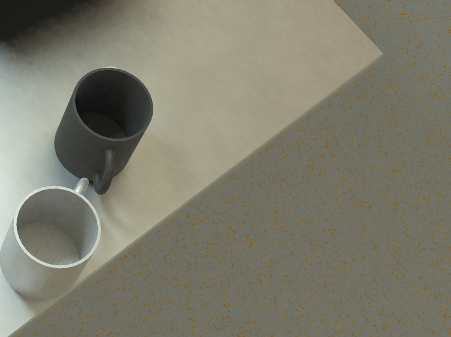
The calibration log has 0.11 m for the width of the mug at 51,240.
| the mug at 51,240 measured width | 0.11 m |
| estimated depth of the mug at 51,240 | 1.56 m |
